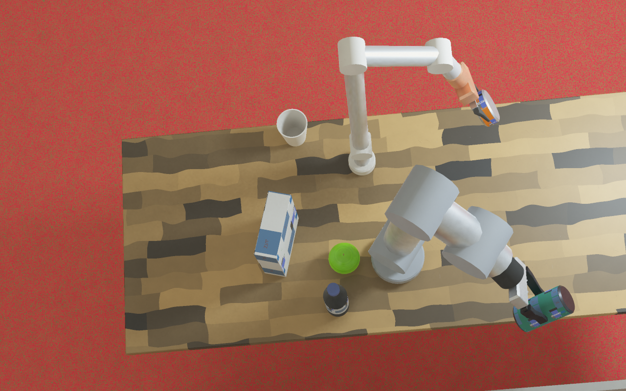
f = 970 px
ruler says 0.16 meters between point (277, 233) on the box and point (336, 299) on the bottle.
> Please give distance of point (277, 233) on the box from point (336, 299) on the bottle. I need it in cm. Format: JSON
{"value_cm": 16}
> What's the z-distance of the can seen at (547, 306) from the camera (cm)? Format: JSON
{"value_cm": 156}
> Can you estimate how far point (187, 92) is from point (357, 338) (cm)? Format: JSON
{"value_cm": 80}
